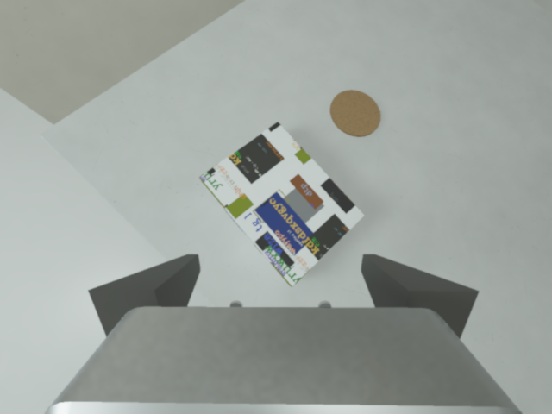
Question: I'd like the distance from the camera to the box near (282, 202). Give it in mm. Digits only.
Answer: 268

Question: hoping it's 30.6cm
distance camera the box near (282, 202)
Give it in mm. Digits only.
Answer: 268

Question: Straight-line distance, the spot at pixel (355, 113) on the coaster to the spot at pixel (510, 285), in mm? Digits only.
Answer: 346

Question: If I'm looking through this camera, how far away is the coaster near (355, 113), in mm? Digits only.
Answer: 351

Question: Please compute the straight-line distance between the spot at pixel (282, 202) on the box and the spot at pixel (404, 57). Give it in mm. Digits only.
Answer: 380

